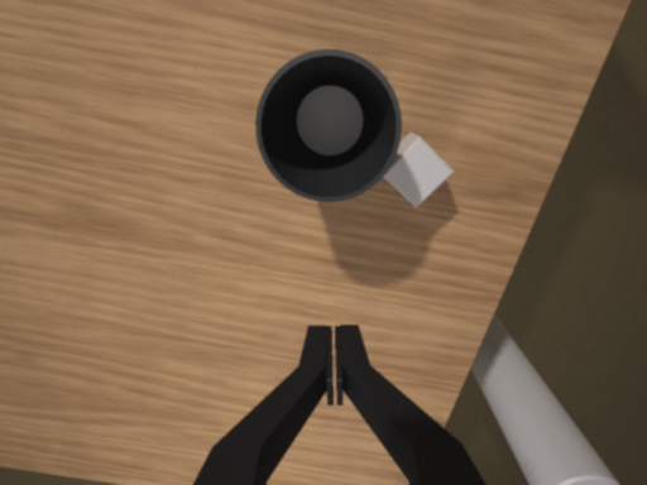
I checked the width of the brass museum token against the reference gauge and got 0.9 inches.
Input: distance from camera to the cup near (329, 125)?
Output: around 10.9 inches
